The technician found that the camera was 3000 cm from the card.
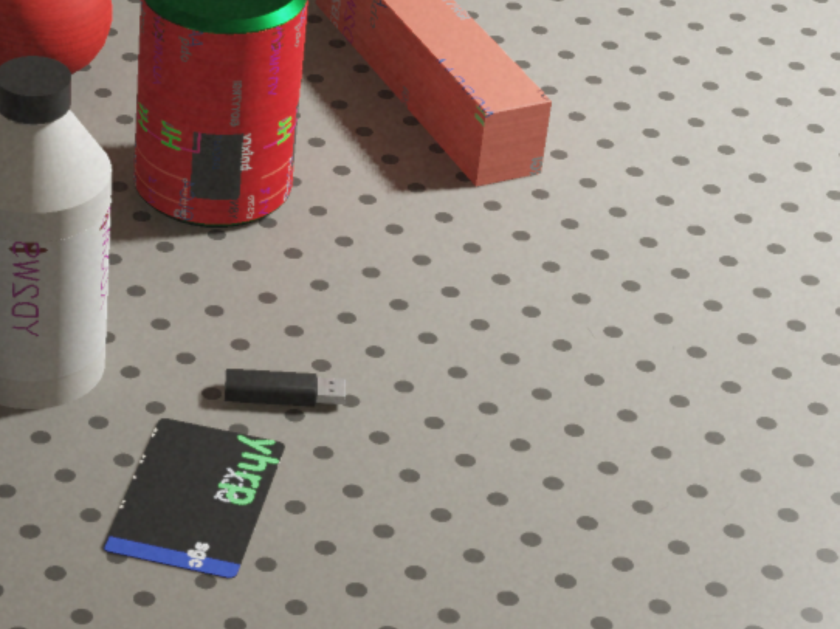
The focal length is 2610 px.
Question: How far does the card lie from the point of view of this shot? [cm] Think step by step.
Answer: 3000 cm can't be right, so I'll go by the picture.
True span ≈ 5.4 cm
Edge pixels: (134, 474), (256, 520)
Apparent span = √((256 − 134)² + (520 − 474)²) = 130 px
Depth = focal length × true span / apparent span = 2610 × 5.4 / 130 = 108.4 cm
